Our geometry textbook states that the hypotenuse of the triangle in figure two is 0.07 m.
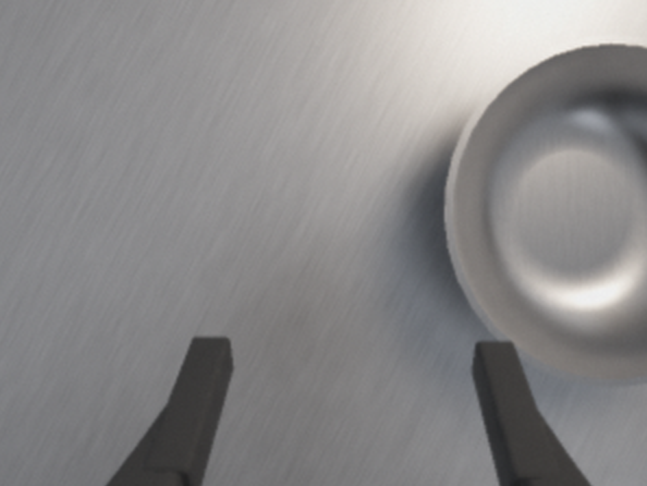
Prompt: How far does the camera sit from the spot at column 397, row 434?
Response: Roughly 0.248 m.

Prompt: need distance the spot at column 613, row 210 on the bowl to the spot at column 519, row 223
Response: Roughly 0.044 m.

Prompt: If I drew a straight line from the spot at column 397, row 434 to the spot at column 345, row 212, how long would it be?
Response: Roughly 0.101 m.

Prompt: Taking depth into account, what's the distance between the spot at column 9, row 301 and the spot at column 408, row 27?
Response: Roughly 0.206 m.

